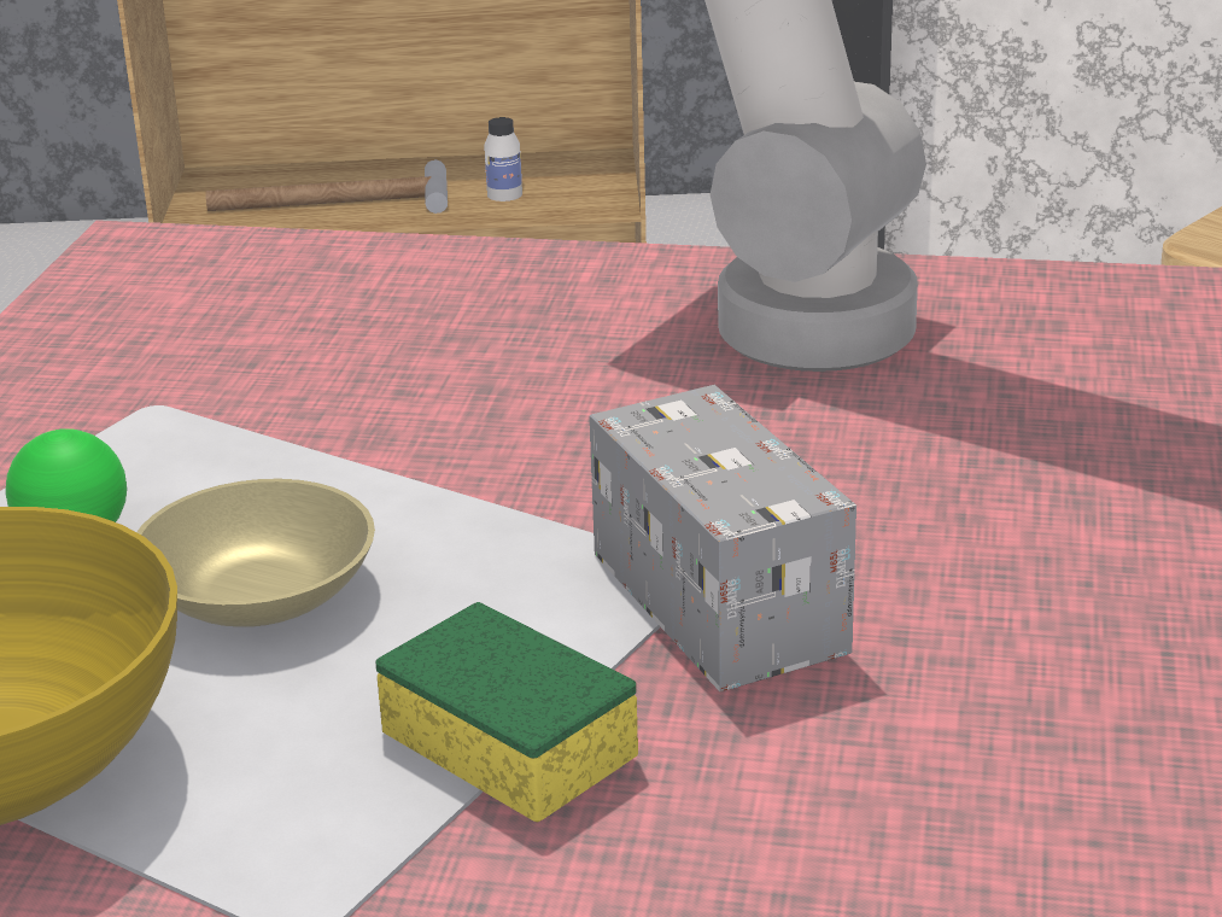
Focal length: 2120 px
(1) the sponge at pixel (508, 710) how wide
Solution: About 6.8 cm across.
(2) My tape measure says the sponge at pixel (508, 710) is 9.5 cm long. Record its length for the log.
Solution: No need to estimate: it's 9.5 cm.
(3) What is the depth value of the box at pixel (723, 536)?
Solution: The depth is 78.8 cm.
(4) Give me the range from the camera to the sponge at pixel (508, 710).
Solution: 75.7 cm.
